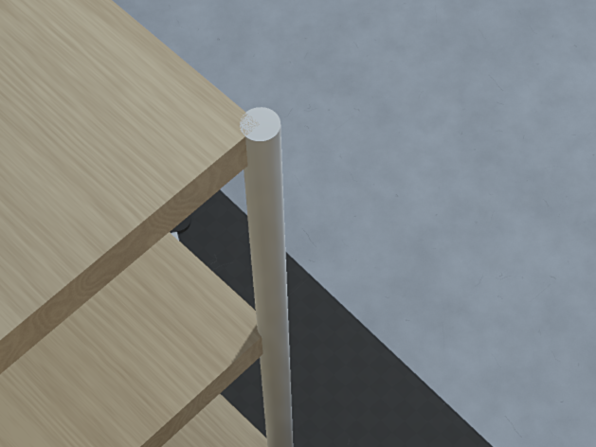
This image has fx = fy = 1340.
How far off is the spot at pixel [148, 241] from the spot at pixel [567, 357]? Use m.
1.093 m
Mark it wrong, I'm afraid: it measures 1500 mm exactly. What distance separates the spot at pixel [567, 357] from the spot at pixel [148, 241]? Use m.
1.5 m
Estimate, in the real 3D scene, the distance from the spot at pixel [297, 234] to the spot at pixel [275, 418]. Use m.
1.241 m
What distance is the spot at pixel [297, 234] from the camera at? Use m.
2.091 m
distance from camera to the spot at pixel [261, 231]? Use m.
0.642 m
